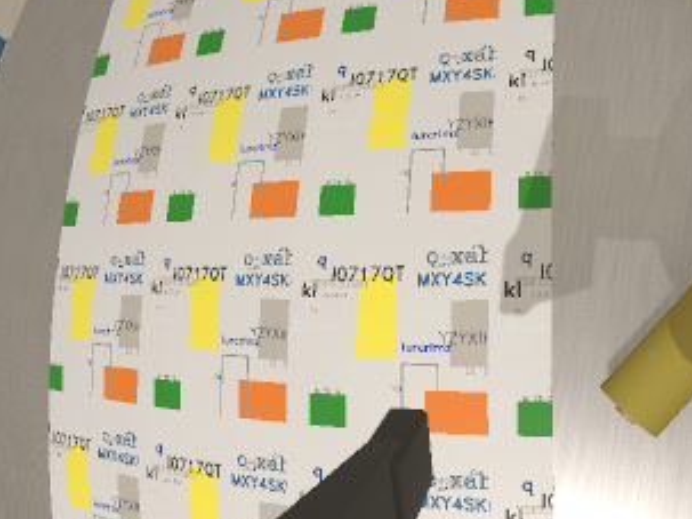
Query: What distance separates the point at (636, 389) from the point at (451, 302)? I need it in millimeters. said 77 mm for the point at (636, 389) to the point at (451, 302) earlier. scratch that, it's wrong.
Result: ~64 mm
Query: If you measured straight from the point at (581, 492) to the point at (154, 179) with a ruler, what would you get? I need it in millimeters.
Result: ~192 mm
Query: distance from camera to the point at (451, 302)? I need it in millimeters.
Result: ~195 mm
